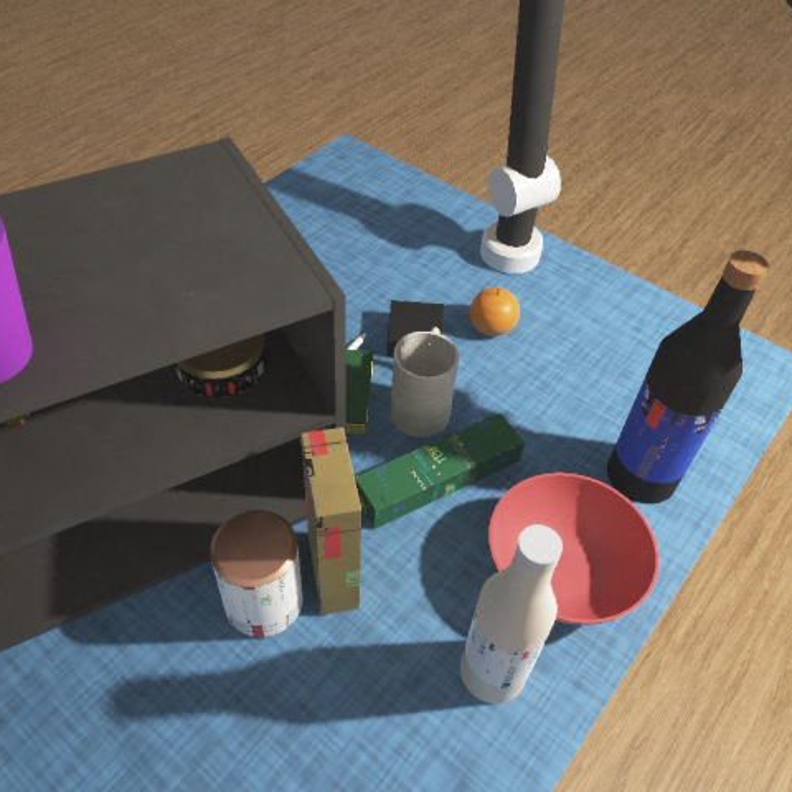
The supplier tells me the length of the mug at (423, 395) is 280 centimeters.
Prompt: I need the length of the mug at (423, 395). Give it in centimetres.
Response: 280 centimeters can't be right. It looks like about 11.6 centimeters.

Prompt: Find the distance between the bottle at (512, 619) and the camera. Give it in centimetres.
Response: About 58 centimeters

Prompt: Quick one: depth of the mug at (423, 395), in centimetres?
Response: About 82.7 centimeters

